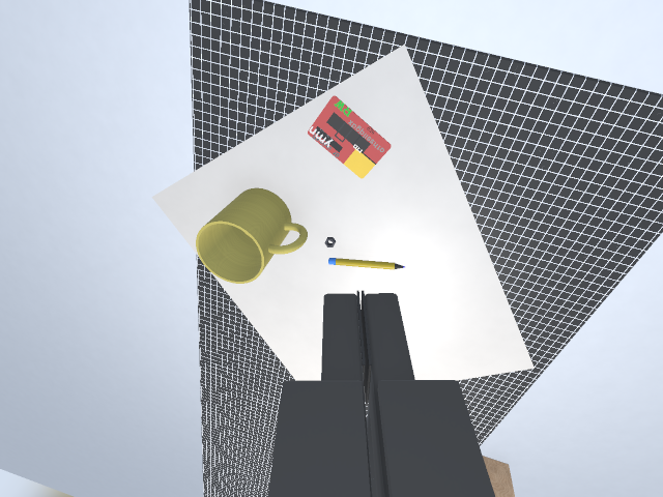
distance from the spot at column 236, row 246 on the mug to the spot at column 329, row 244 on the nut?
12.7 cm
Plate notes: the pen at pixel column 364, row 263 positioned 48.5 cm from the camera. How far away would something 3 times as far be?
145.5 cm
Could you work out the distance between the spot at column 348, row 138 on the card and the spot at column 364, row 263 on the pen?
17 cm
